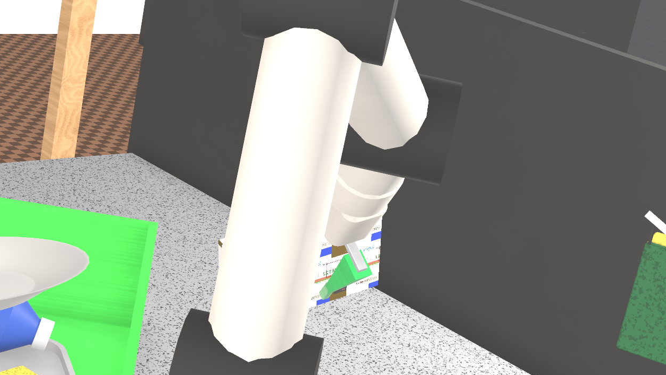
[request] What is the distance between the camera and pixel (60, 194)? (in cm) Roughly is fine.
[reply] 174 cm
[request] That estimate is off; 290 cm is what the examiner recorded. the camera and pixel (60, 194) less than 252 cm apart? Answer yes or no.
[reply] No
